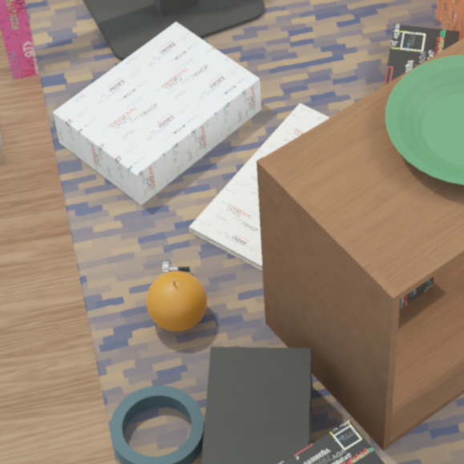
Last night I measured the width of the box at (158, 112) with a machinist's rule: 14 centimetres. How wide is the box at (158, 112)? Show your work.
True size ≈ 14.0 cm (as stated)
No estimate is needed, so the answer is 14.0 cm.
